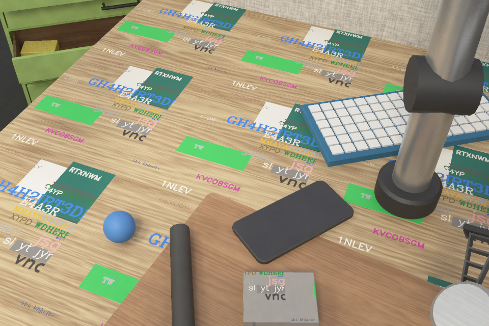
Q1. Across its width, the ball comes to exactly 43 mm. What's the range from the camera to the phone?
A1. 800 mm.

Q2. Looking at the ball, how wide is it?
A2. 43 mm.

